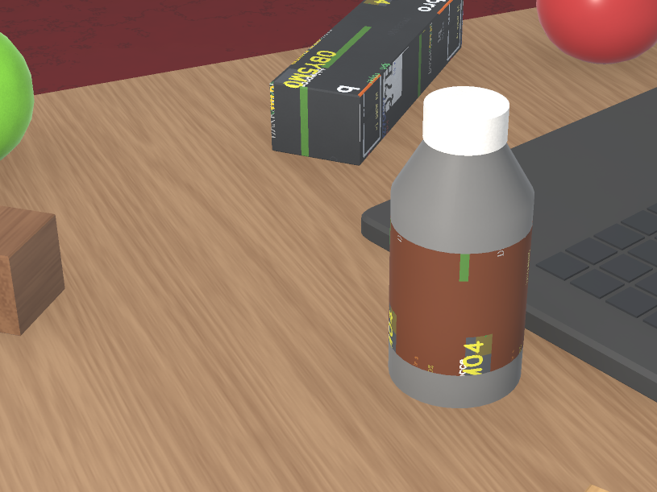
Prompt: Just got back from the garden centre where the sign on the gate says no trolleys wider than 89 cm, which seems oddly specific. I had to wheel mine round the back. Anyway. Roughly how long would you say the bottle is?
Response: 12 cm.

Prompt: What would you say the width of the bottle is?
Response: 5.1 cm.

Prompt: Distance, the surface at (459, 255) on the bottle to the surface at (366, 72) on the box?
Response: 23.5 cm.

